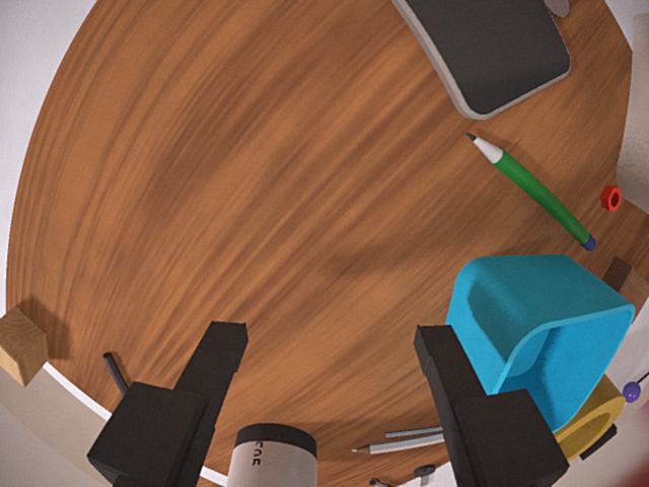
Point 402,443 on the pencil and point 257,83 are 23 cm apart.
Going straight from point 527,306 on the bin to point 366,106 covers 9 cm.
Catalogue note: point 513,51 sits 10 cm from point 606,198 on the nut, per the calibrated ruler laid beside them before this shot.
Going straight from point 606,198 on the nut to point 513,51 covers 10 cm.
